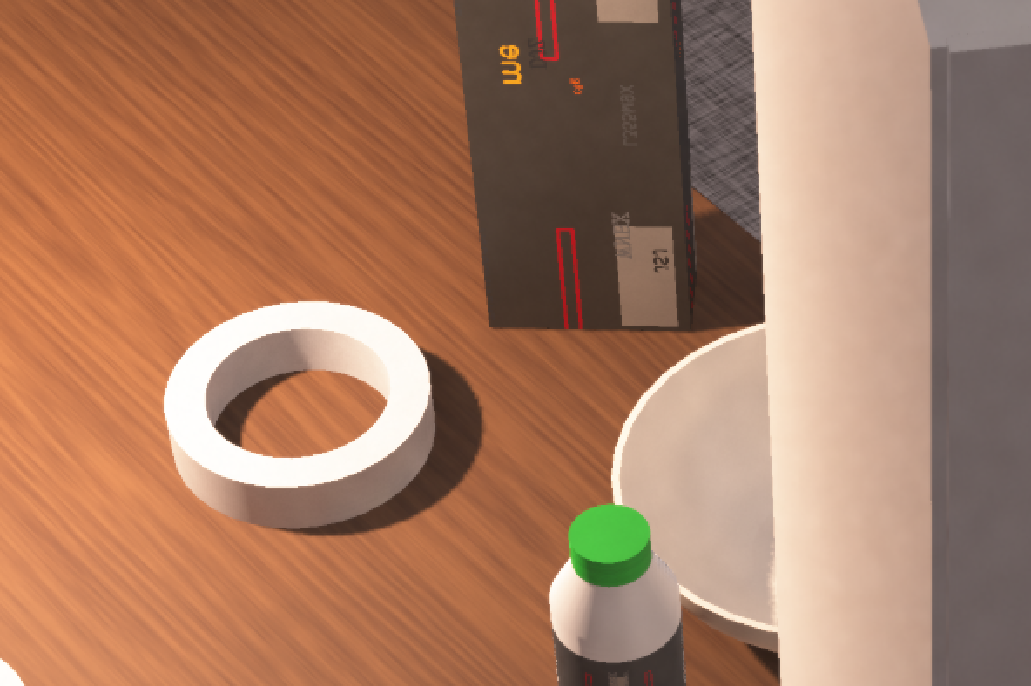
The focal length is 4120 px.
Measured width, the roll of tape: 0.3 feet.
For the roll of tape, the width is 0.3 feet.
